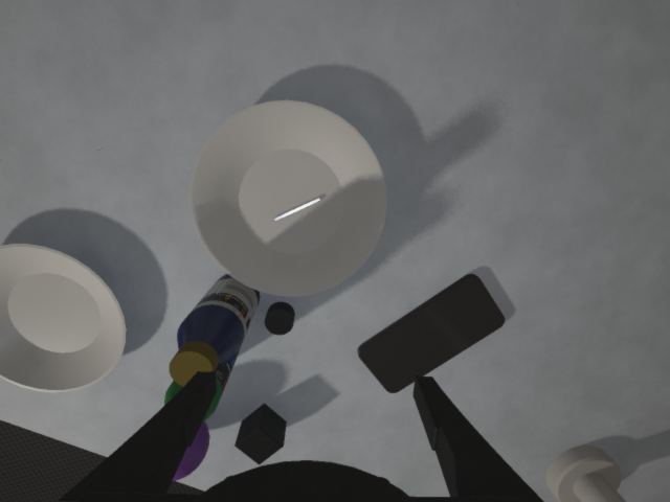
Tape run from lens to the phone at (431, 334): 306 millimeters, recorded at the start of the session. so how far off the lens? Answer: 306 millimeters
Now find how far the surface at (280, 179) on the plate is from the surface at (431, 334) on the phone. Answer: Approx. 198 millimeters
